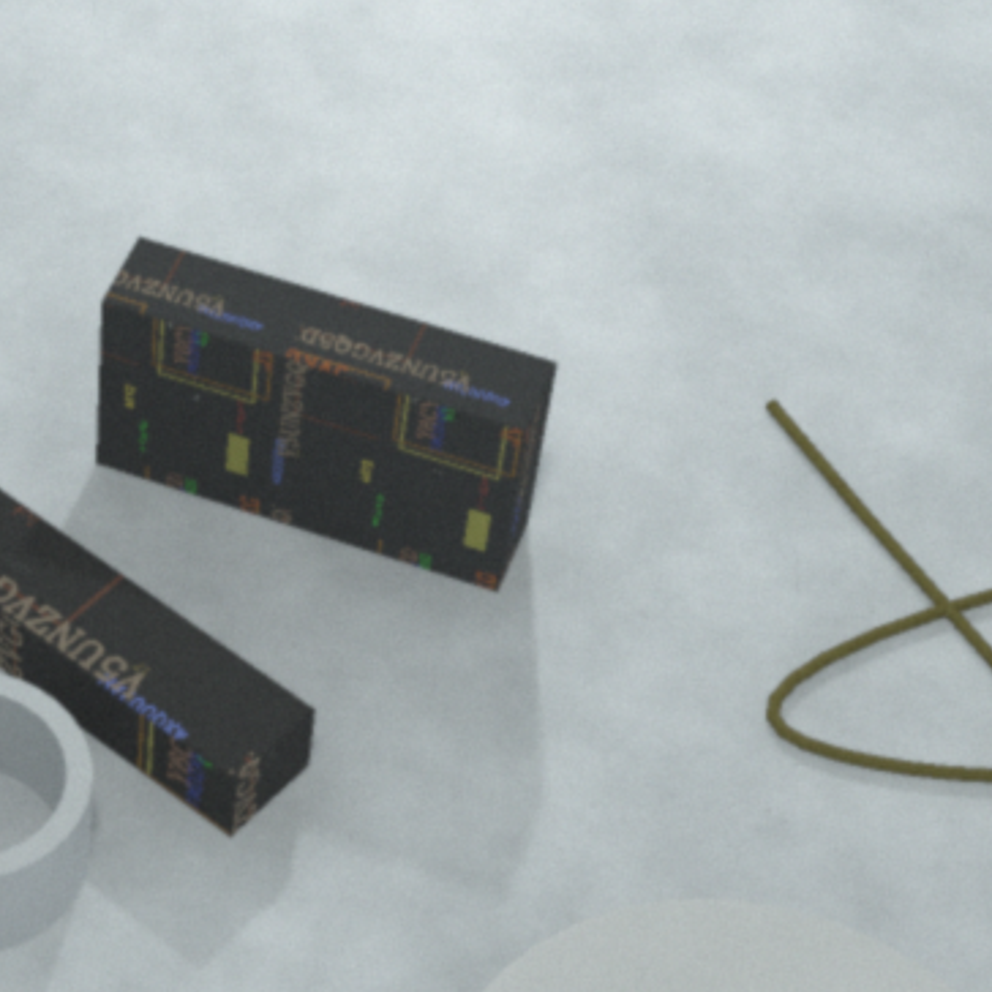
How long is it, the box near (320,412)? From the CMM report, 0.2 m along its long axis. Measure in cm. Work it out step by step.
True size = 20.0 cm (given)
No estimate is needed, so the answer is 20.0 cm.
